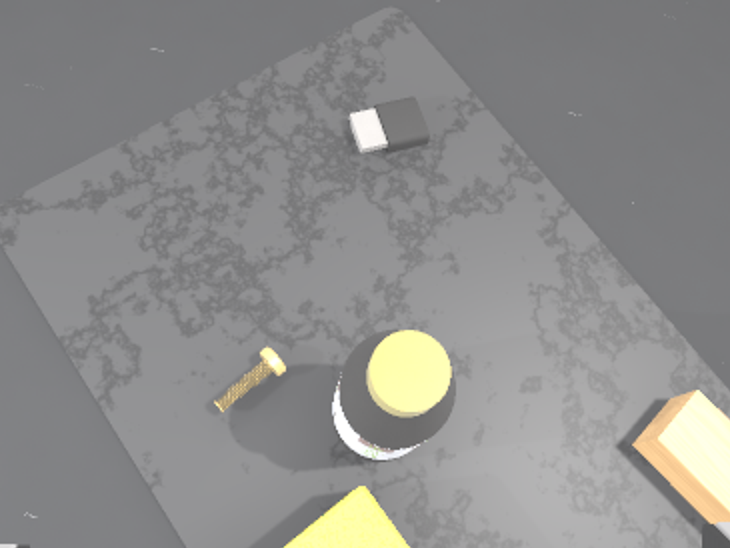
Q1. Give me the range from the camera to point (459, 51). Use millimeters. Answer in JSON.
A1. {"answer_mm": 438}

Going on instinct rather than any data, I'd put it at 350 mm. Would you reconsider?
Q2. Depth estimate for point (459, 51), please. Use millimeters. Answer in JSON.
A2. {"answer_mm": 438}

